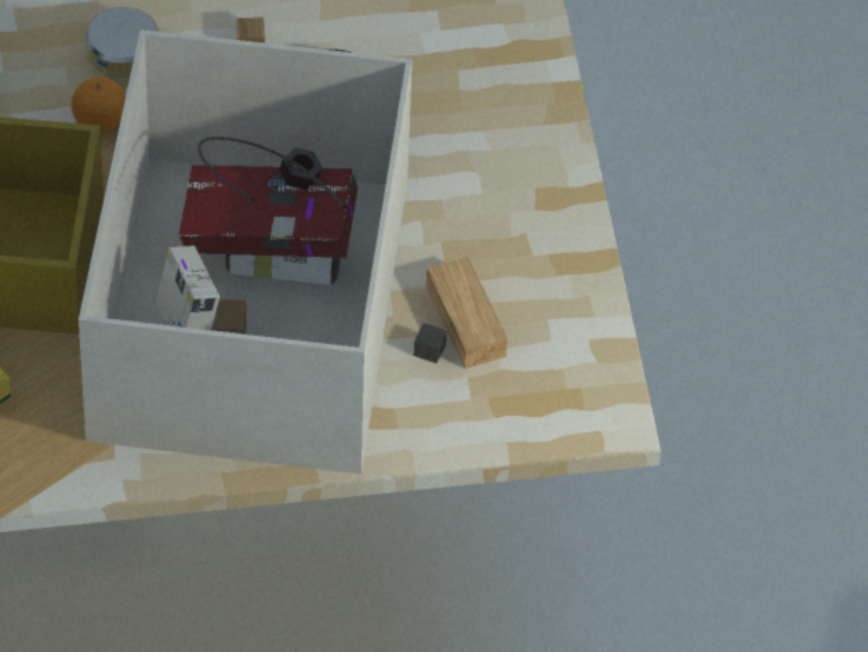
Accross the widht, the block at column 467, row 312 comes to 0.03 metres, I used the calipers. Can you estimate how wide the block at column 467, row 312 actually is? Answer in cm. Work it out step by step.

Physical size = 3.0 cm (your figure)
Answer: 3.0 cm
